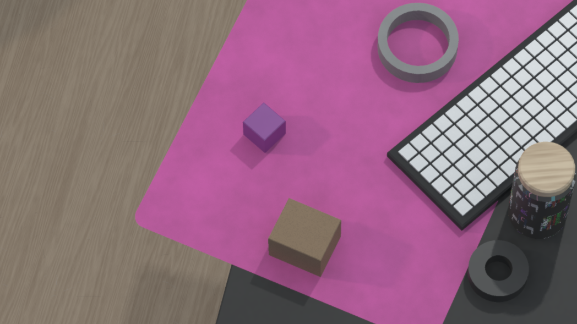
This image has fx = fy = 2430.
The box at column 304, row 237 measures 0.07 m across.
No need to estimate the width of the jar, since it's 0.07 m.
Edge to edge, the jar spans 0.07 m.
